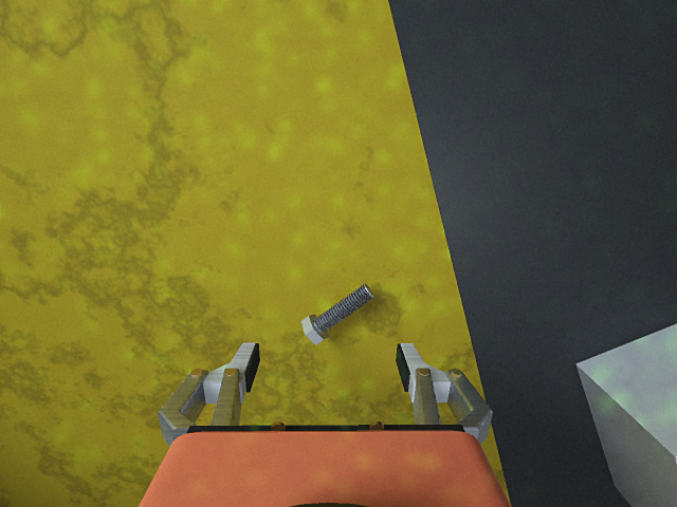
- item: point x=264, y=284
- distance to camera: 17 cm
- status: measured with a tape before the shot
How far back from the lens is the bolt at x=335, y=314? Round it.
17 cm

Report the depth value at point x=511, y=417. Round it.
21 cm

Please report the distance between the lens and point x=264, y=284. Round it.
17 cm

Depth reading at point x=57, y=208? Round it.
15 cm

